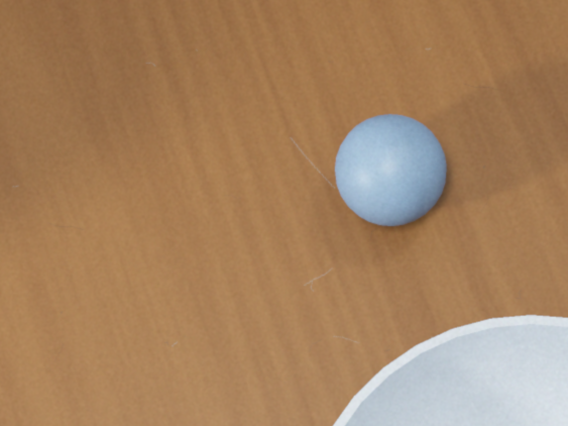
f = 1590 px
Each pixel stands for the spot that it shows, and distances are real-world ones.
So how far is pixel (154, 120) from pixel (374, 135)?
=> 9.4 centimeters
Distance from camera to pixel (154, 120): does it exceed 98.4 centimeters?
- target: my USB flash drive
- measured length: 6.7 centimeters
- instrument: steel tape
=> No
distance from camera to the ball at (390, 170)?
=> 54.8 centimeters
